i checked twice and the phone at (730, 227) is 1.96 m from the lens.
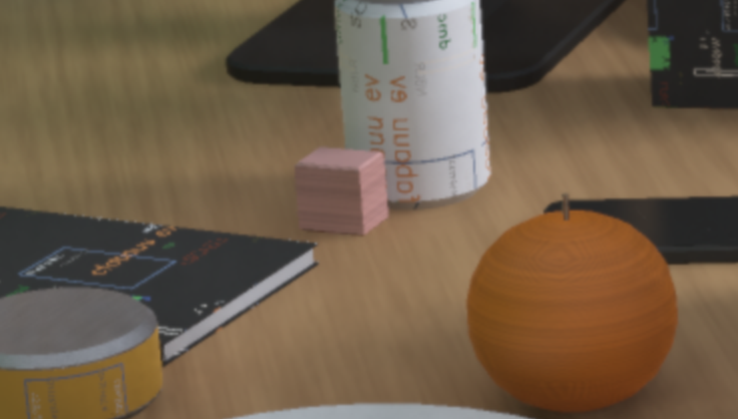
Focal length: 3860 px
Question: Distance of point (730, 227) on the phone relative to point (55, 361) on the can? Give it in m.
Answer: 0.39

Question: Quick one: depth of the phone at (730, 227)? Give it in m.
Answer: 1.96

